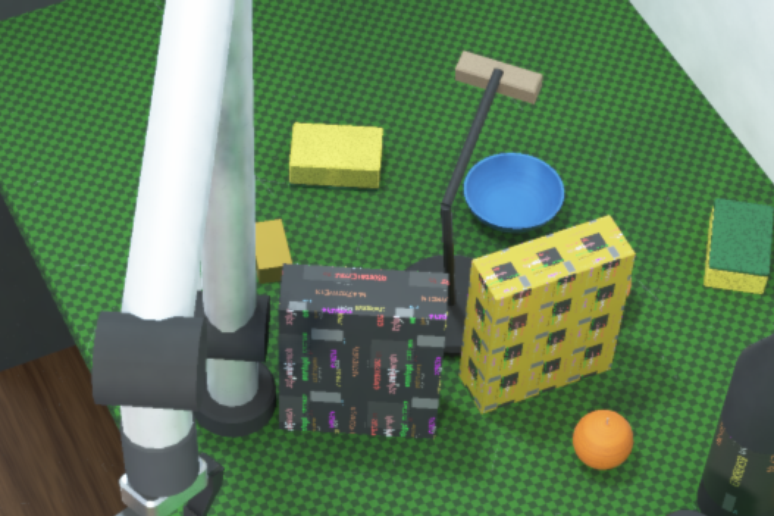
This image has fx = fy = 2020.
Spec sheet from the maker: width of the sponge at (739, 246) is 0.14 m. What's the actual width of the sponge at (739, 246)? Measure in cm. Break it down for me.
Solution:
True size ≈ 14.0 cm (given)
No estimate is needed, so the answer is 14.0 cm.
